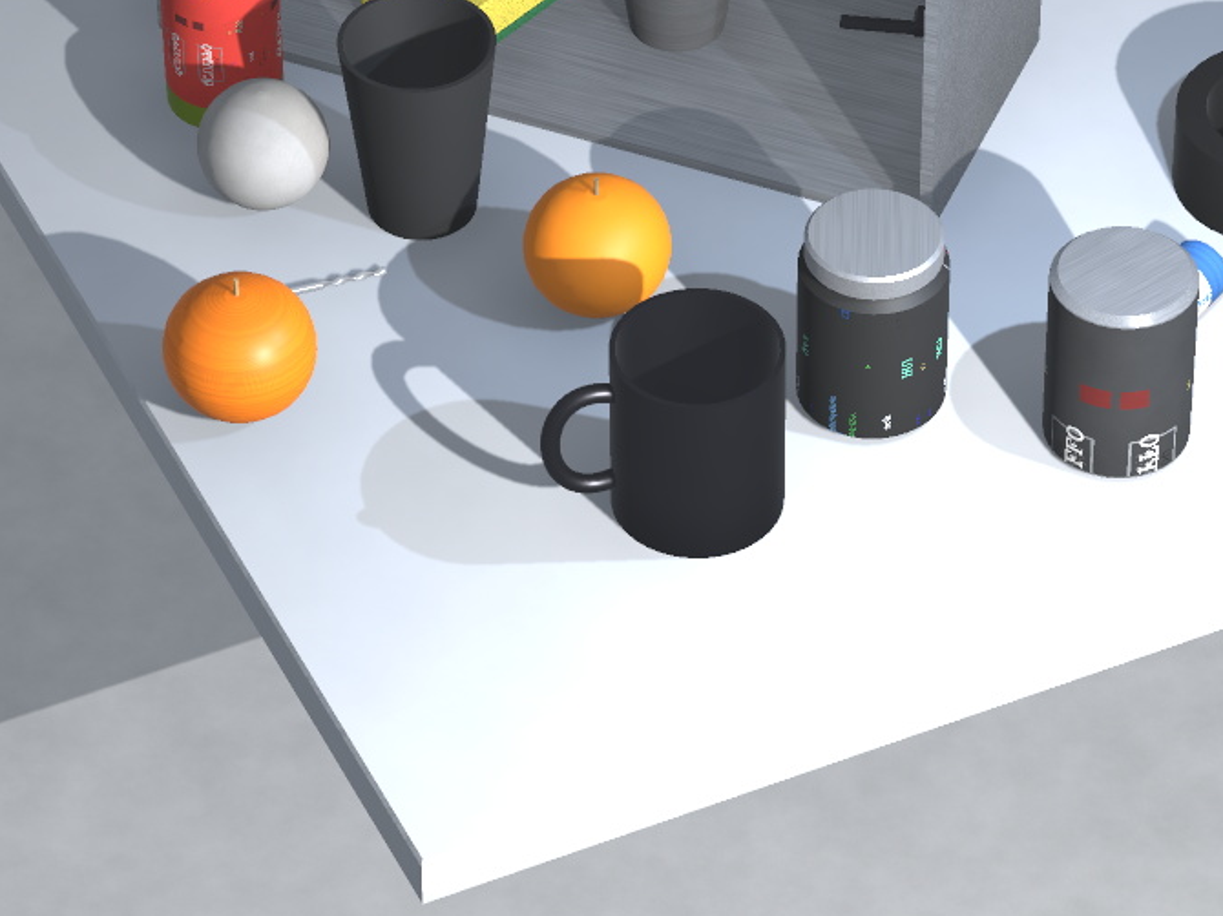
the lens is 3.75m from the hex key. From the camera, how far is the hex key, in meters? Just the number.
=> 3.75
